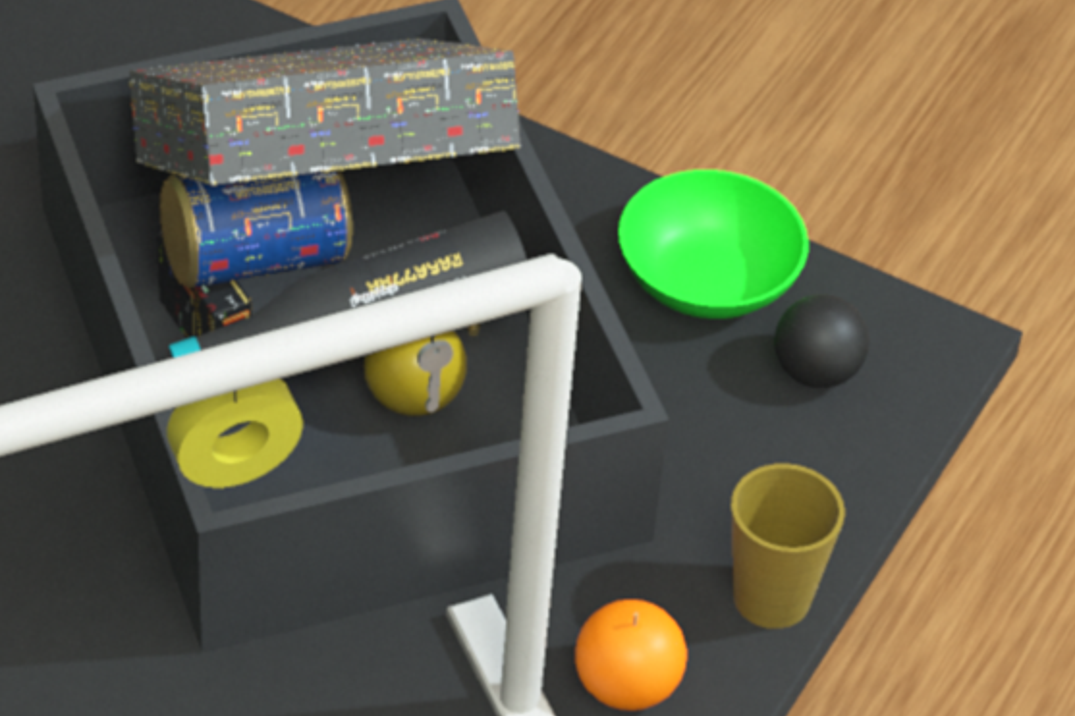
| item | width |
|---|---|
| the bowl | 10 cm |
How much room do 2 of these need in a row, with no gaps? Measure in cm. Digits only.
20
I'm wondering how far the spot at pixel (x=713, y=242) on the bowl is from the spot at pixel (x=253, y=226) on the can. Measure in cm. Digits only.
28
